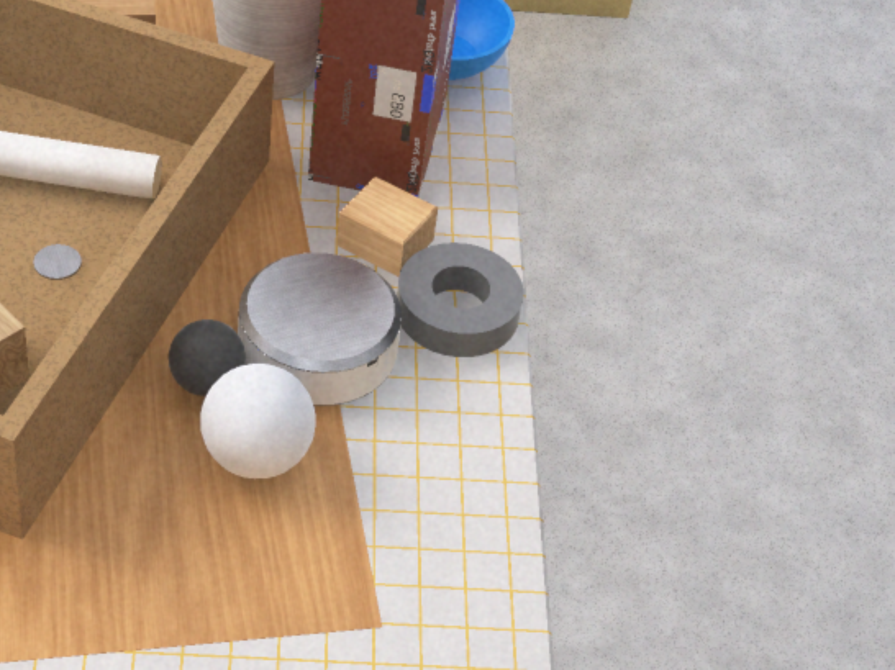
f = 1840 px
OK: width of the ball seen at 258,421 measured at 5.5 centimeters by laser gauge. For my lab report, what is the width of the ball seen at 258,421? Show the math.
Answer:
True span ~ 5.5 cm (given)
No estimate is needed, so the answer is 5.5 cm.
